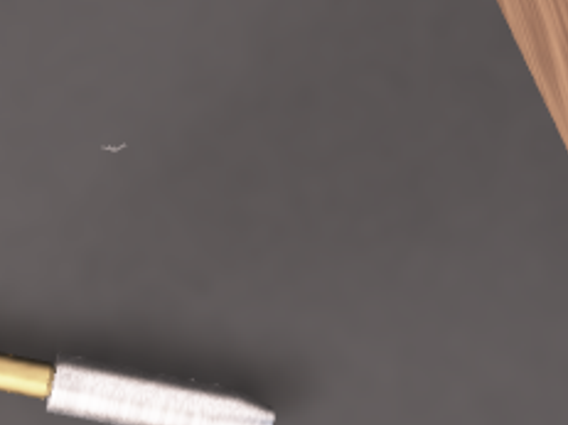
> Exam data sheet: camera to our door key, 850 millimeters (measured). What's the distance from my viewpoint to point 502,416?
189 millimeters.
